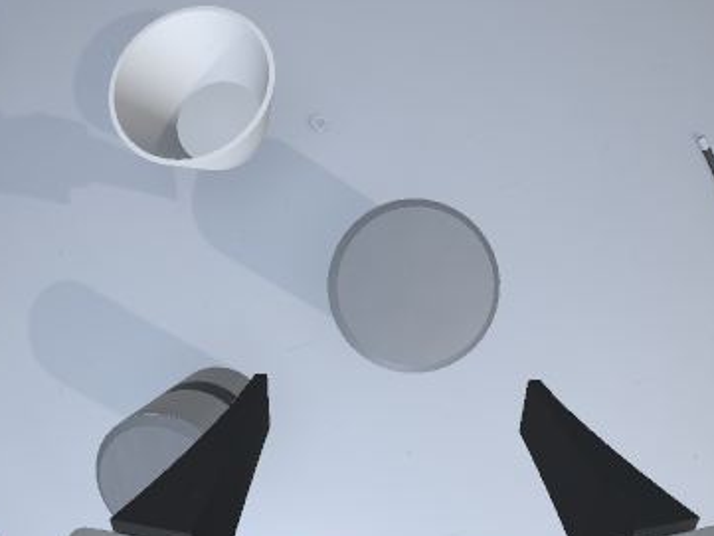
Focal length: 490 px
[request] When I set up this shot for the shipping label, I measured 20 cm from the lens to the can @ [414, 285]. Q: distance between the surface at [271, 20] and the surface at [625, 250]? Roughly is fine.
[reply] around 30 cm
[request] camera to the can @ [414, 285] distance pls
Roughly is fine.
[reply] 20 cm
